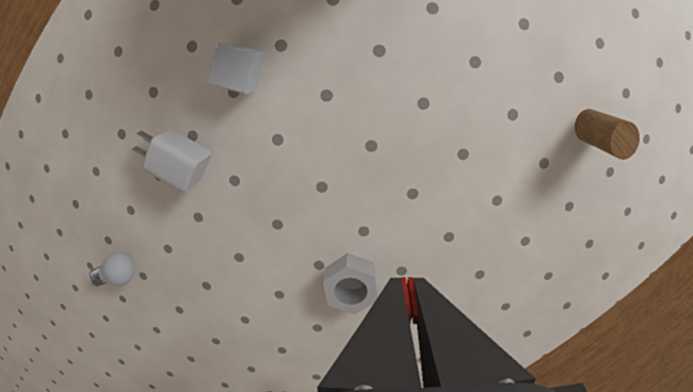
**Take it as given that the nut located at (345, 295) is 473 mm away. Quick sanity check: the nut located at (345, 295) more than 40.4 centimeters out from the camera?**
yes

